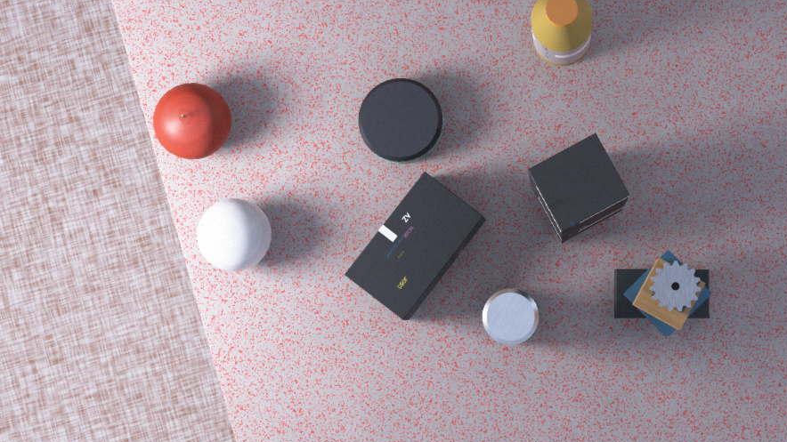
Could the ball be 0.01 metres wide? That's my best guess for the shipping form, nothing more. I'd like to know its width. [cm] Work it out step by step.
Distance from the camera ≈ 164.4 cm
Edges: (197, 234), (271, 234)
Span in pixels = 271 - 197 = 74 px
Focal length ≈ 1670 px
Real span = distance from the camera · span in pixels / focal length = 164.4 · 74 / 1670 = 7.3 cm
